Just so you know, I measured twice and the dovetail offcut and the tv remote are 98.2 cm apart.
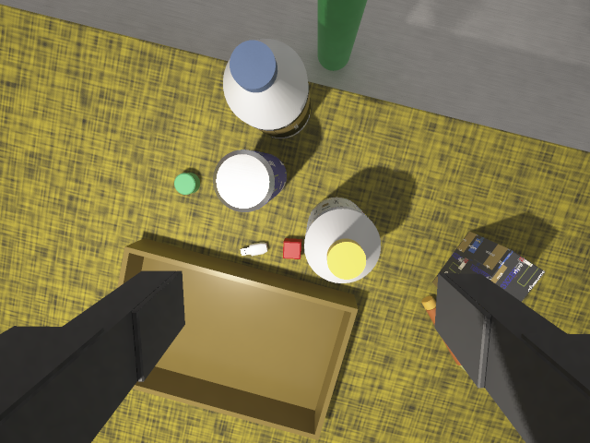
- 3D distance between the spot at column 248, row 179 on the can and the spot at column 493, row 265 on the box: 24.5 cm
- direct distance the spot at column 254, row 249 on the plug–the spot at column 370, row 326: 17.3 cm
